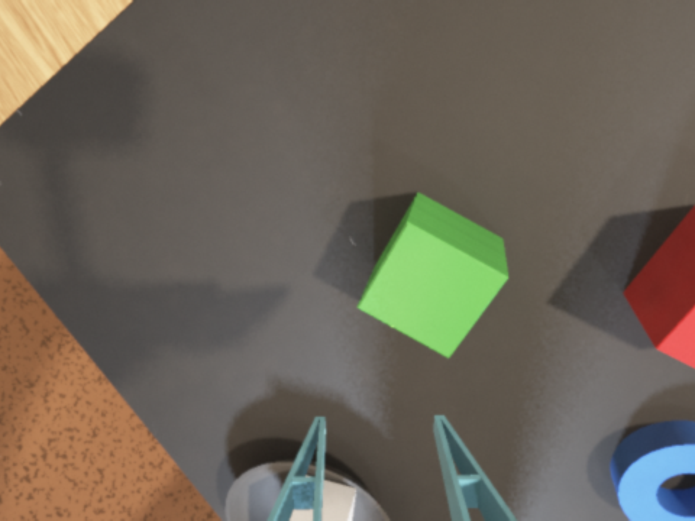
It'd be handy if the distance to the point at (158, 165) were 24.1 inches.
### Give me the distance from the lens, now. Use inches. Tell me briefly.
The point at (158, 165) is at a depth of 11.4 inches.

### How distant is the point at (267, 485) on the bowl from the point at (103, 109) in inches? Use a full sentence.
Measured point to point, the point at (267, 485) on the bowl and the point at (103, 109) are 10.7 inches apart.

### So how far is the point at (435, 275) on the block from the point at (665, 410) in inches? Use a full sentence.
Measured in 3D, the distance from the point at (435, 275) on the block to the point at (665, 410) is 6.5 inches.

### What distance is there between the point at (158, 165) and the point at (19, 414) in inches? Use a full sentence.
The Euclidean distance from the point at (158, 165) to the point at (19, 414) measures 14 inches.

